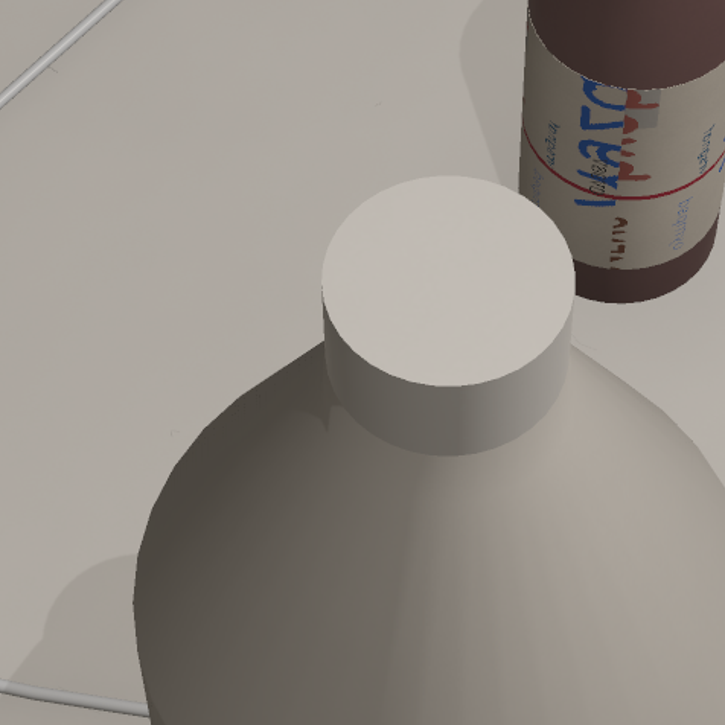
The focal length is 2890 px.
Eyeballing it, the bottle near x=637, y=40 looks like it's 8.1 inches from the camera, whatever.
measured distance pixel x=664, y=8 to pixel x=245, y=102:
6.2 inches
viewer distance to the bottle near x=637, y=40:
24.7 inches
